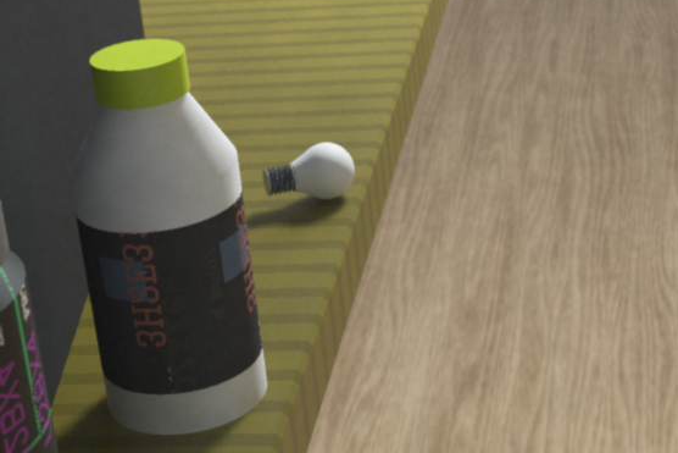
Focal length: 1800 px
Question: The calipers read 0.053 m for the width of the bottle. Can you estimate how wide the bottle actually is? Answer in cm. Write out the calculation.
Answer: True size ≈ 5.3 cm (your figure)
There's nothing to calculate: the width is 5.3 cm.
